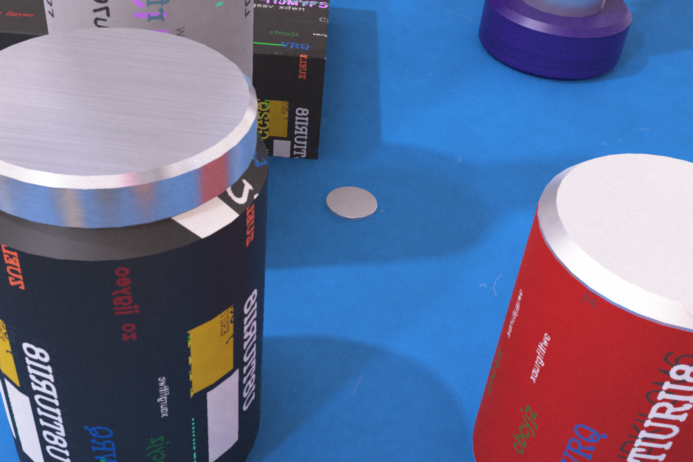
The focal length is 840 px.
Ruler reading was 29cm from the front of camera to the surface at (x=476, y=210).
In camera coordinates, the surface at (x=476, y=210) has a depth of 29cm.
